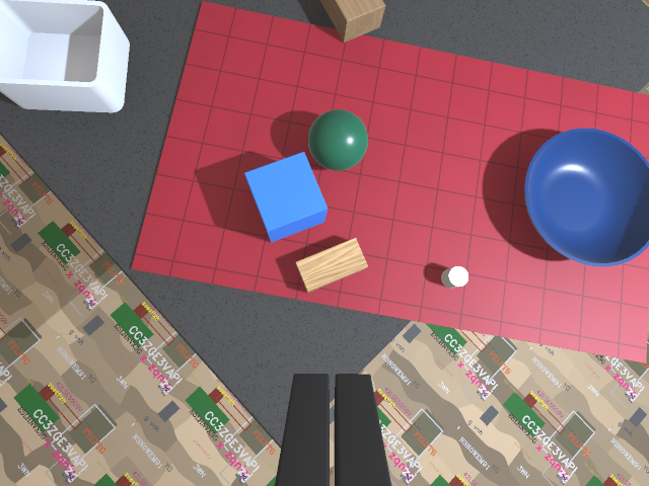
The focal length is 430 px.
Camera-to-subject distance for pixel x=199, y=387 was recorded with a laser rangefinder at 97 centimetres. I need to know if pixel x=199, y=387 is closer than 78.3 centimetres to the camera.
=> Nope
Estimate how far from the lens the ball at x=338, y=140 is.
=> 31.5 centimetres
